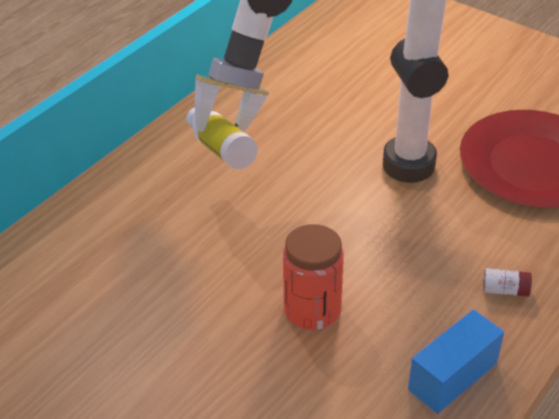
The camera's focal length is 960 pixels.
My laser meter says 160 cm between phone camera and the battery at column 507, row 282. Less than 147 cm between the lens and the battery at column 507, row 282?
No
